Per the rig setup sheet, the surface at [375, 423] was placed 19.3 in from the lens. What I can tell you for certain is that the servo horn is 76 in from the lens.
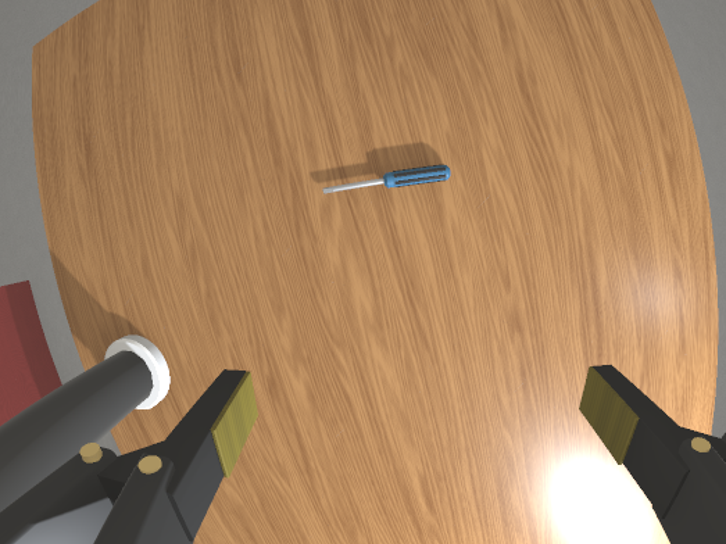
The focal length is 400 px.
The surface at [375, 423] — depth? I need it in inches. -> 19.3 in
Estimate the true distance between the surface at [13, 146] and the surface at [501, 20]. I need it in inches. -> 86.2 in
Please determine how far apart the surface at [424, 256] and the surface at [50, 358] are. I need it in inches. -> 76.5 in
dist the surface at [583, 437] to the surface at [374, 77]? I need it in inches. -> 22.5 in
